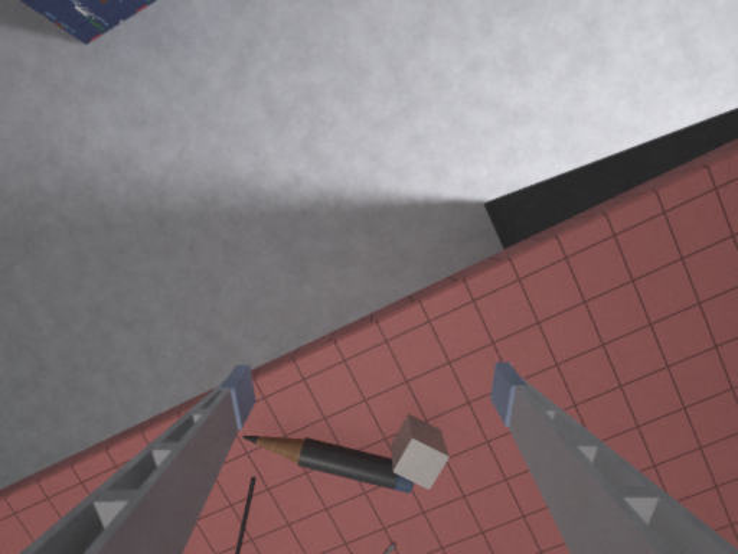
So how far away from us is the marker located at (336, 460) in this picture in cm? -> Around 18.4 centimeters
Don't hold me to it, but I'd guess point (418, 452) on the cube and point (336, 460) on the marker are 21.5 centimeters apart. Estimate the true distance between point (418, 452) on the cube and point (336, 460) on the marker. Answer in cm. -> Around 5.3 centimeters
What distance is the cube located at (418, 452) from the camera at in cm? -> Around 17.1 centimeters
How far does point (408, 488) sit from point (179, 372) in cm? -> Around 98.8 centimeters
